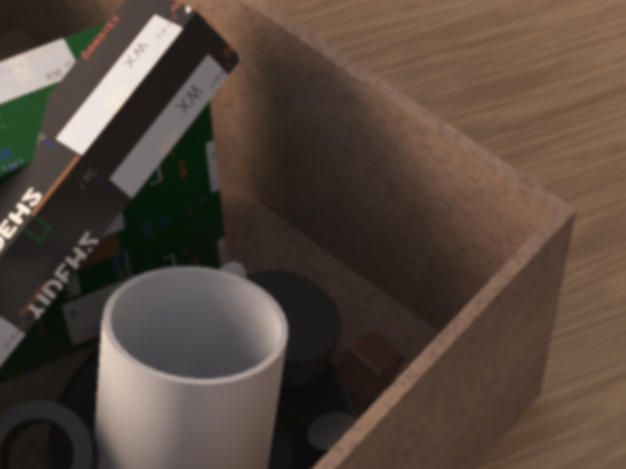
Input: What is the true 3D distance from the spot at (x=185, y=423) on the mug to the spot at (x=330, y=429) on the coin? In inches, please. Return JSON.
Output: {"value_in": 5.3}
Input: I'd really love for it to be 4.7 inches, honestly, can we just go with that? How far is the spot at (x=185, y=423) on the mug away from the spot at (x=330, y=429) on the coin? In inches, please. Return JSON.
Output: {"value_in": 5.3}
